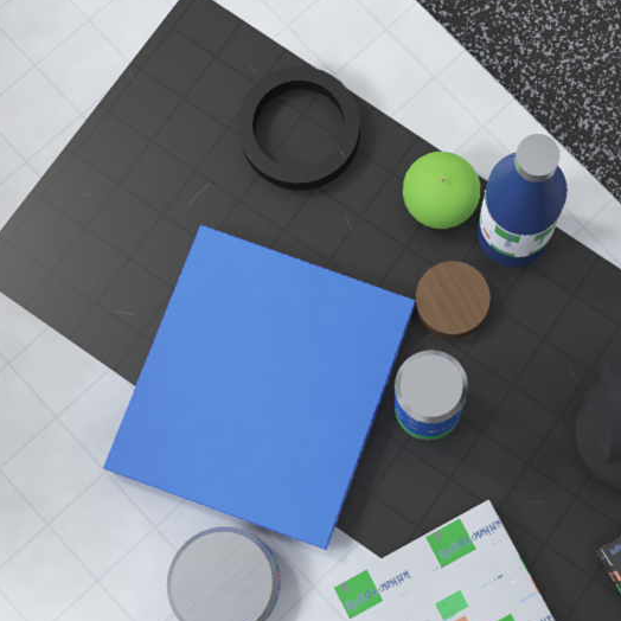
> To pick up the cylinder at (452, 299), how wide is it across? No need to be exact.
The physical width of the cylinder at (452, 299) comes out to 6 cm.
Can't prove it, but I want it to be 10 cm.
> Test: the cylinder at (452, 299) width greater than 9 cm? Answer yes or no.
No.
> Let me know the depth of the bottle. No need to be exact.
The z-distance from the camera to the bottle is 111 cm.
